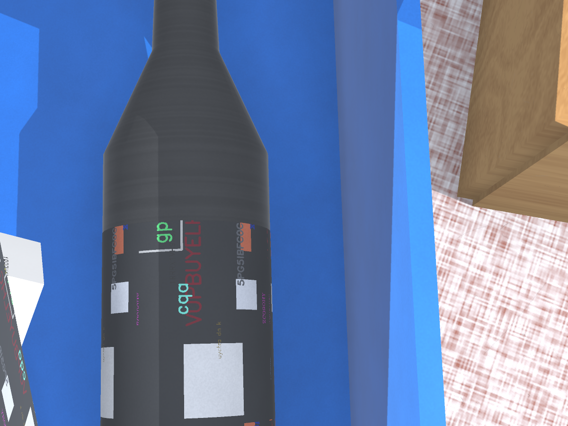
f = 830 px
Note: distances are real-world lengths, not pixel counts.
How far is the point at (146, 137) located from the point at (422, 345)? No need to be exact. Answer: Around 16 centimeters
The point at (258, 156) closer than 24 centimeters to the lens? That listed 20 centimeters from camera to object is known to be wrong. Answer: No
